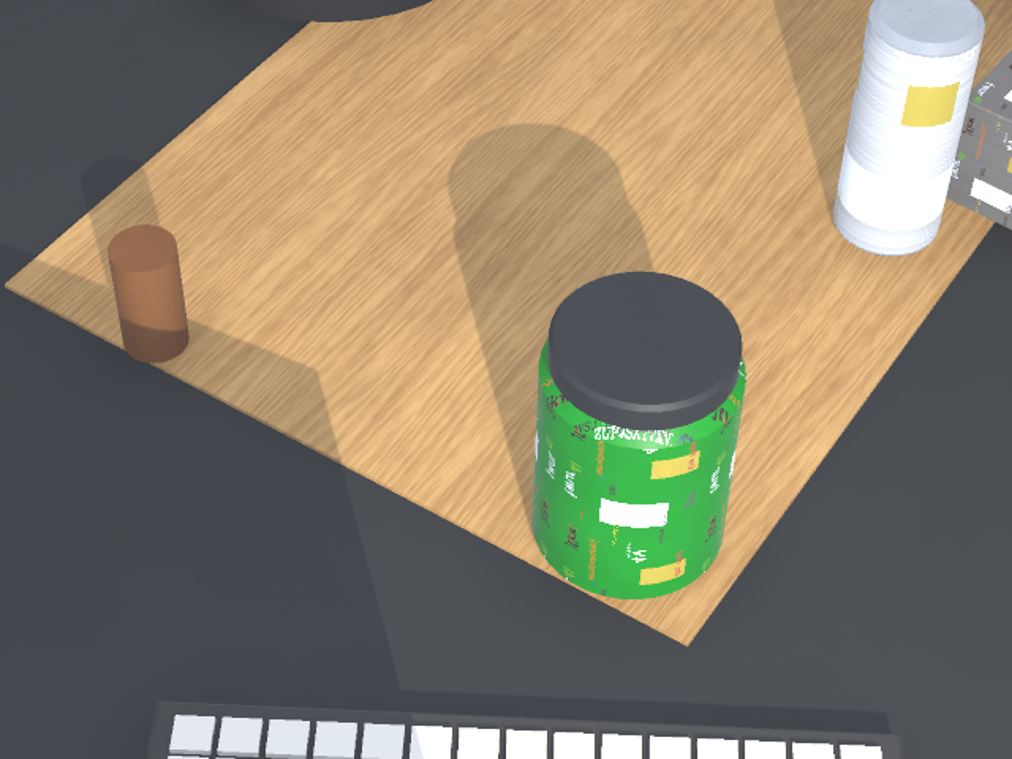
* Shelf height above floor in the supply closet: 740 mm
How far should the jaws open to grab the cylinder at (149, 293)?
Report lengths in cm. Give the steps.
Depth ≈ 96.5 cm
Edges: (115, 299), (182, 288)
Span in pixels = √((182 − 115)² + (299 − 288)²) = 68 px
Focal length ≈ 2100 px
Actual span = depth × span in pixels / focal length = 96.5 × 68 / 2100 = 3.1 cm
